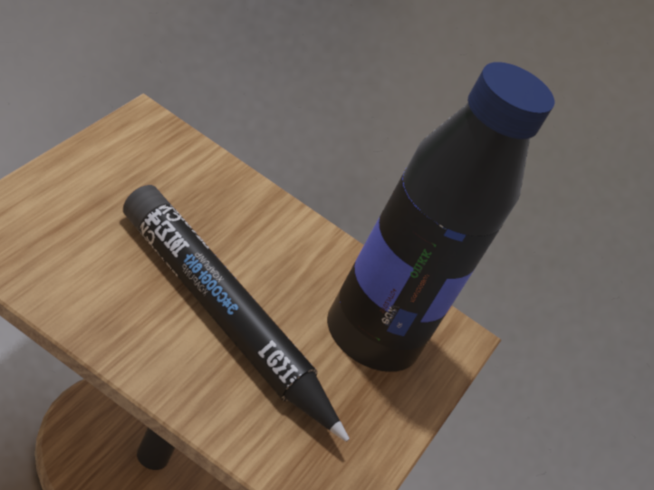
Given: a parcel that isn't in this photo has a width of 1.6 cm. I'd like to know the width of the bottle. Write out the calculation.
Depth ≈ 48.4 cm
Opposite edges: (395, 188), (489, 245)
Size in pixels = sqrt((489 - 395)^2 + (245 - 188)^2) = 110 px
Focal length ≈ 1210 px
Physical size = depth * size in pixels / focal length = 48.4 * 110 / 1210 = 4.4 cm
